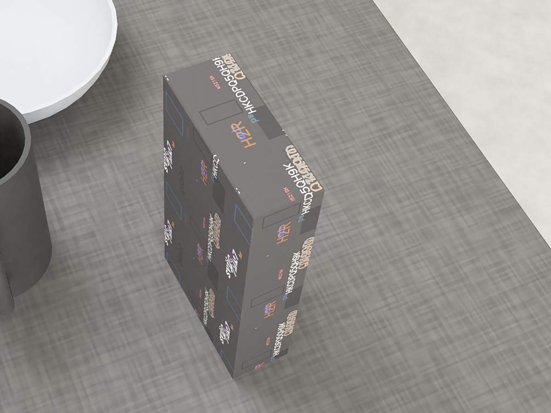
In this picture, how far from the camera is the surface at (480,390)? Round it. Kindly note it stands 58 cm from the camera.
58 cm

